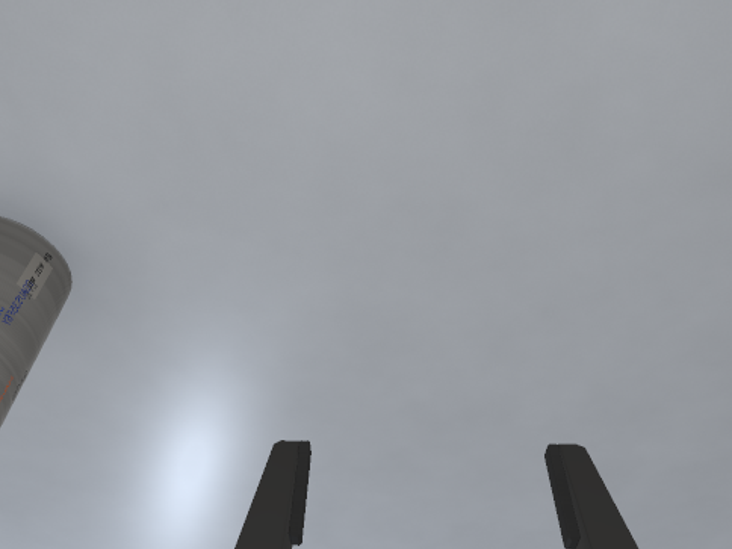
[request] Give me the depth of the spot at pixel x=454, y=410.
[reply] Somewhere near 0.312 m.
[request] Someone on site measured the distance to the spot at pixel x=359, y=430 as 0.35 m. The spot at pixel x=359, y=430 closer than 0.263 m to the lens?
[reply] No.
